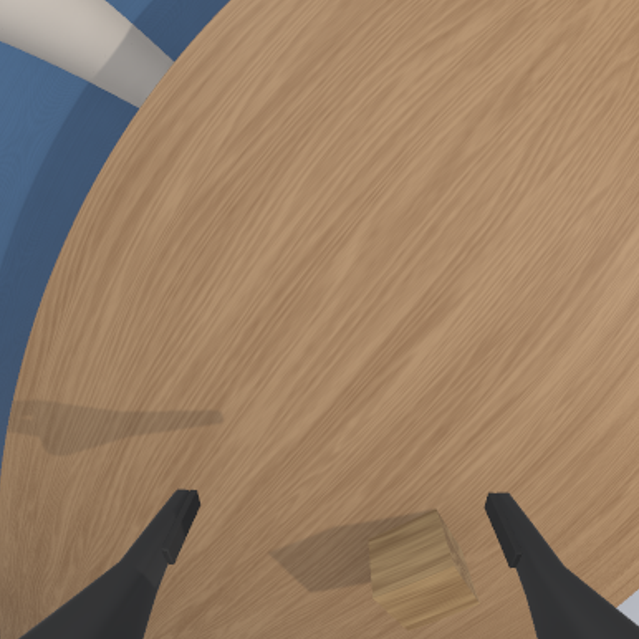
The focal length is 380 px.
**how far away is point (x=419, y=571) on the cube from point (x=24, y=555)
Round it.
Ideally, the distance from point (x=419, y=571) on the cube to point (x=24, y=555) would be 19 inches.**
16 inches

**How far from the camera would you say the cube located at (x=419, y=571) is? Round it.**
7 inches

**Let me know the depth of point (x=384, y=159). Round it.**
7 inches

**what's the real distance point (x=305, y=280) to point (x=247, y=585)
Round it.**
9 inches

